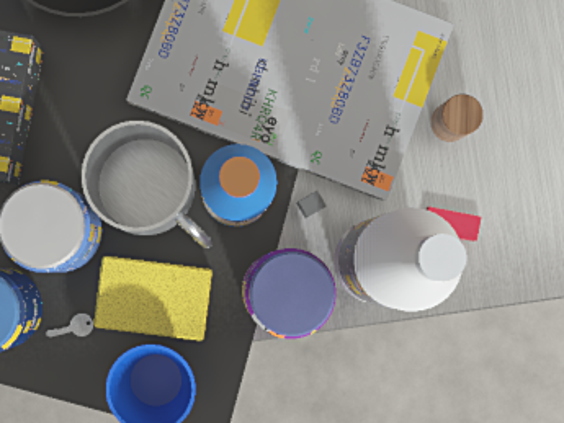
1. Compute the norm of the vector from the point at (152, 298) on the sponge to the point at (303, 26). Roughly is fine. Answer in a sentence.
The point at (152, 298) on the sponge and the point at (303, 26) are 11 inches apart.
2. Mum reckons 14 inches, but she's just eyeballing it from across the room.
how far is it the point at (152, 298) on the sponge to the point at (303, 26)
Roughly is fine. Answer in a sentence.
The distance from the point at (152, 298) on the sponge to the point at (303, 26) is 11 inches.
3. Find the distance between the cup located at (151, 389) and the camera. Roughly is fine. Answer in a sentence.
The camera sees the cup located at (151, 389) at a depth of 39 inches.
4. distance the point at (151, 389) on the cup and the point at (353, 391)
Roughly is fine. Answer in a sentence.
The 3D distance between the point at (151, 389) on the cup and the point at (353, 391) comes to 28 inches.
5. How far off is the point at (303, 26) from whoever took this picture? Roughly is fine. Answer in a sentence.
The depth of the point at (303, 26) is 40 inches.
